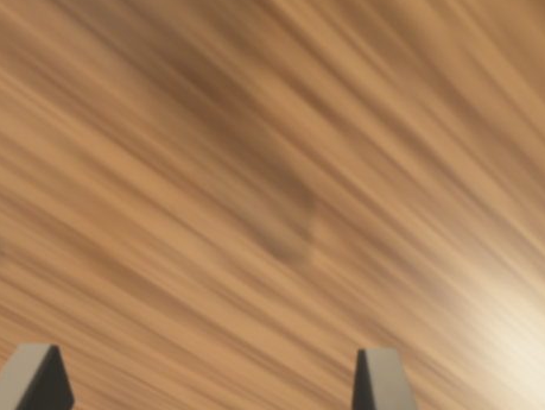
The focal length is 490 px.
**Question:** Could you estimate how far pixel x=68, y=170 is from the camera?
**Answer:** 104 millimeters

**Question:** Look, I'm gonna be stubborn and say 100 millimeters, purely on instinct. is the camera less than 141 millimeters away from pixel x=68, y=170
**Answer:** yes

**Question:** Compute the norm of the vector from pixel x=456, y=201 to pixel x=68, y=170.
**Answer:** 83 millimeters

